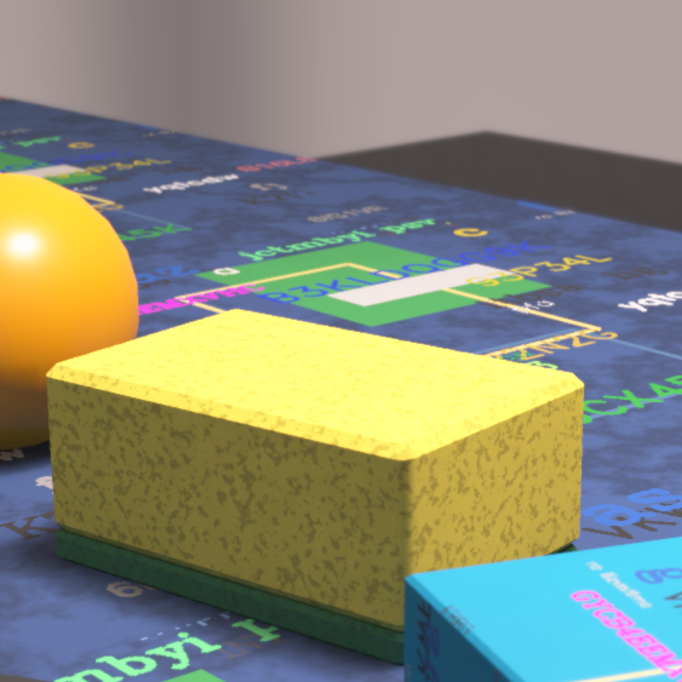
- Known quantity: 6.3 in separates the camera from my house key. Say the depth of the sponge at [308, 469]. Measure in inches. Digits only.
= 13.6
